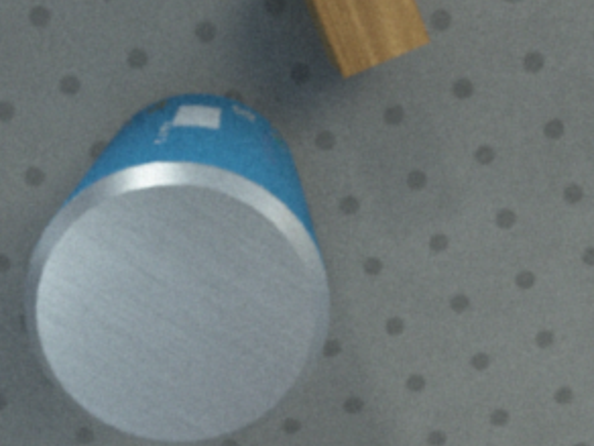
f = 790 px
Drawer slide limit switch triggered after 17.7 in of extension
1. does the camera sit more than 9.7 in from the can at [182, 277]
No
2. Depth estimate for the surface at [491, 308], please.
About 12.4 in
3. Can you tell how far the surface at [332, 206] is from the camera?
About 11.7 in
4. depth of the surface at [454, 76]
About 11.2 in
